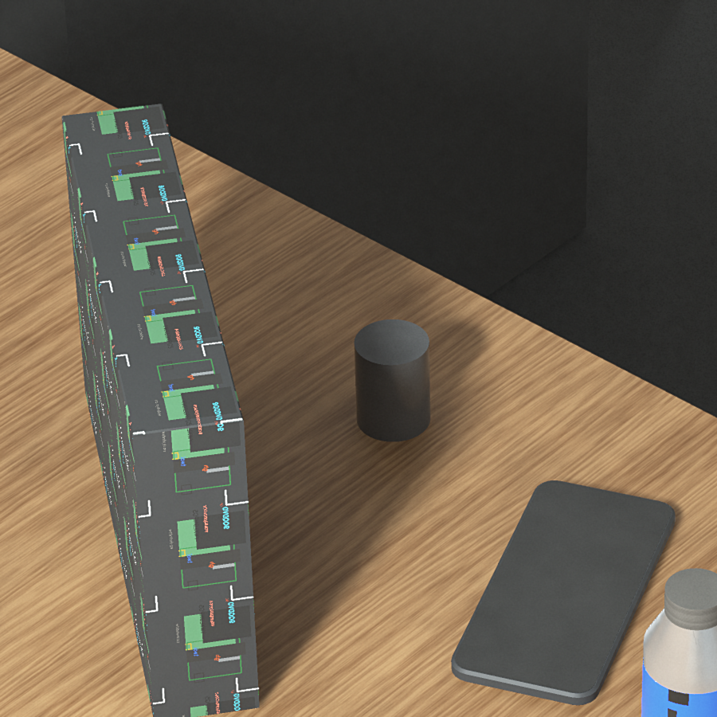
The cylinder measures 0.04 metres across.
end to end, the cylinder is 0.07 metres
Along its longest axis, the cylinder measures 0.07 metres.
